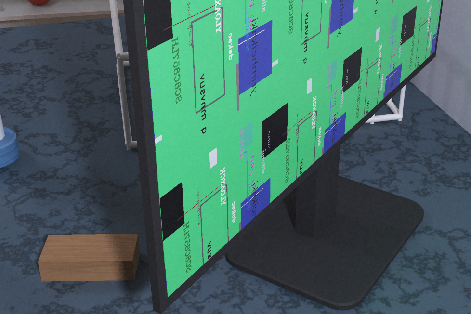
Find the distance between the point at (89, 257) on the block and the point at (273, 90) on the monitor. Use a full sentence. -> Measured point to point, the point at (89, 257) on the block and the point at (273, 90) on the monitor are 0.299 metres apart.
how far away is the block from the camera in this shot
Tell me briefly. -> Measured from the camera, the block is 0.773 metres away.
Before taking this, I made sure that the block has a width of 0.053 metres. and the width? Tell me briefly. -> In reality, the block is 0.053 metres wide.
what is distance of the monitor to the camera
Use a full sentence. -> Relative to the camera, the monitor sits at a depth of 0.631 metres.
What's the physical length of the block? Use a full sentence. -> The overall length of the block works out to 0.104 metres.
